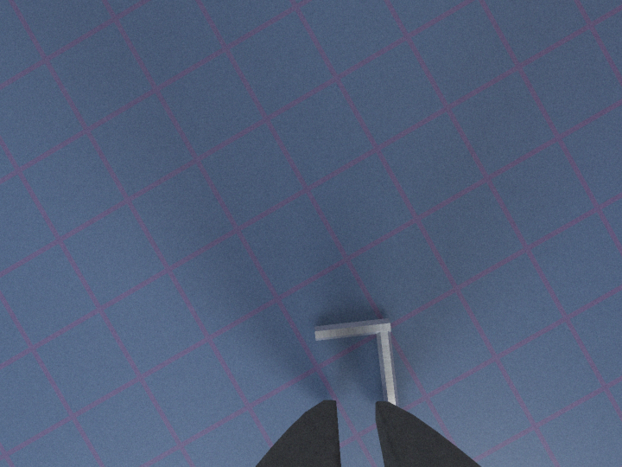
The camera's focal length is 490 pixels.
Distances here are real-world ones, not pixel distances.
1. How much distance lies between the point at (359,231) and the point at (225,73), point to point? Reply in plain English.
Roughly 6.2 cm.
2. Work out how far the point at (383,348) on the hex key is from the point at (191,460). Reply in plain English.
6.8 cm
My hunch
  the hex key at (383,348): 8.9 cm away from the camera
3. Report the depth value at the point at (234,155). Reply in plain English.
The point at (234,155) sits about 14.6 cm away.
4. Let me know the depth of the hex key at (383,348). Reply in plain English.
It's roughly 14.4 cm from the lens.
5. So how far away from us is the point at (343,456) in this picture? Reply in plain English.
Its depth is about 14.9 cm.
